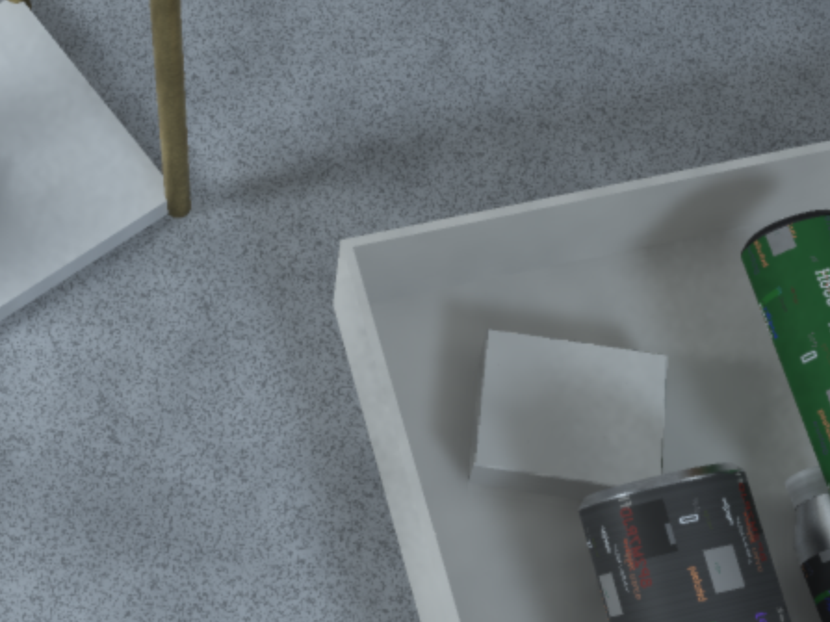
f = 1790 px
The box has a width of 88mm.
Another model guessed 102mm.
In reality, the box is 88mm wide.
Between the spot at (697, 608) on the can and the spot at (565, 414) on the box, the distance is 127mm.
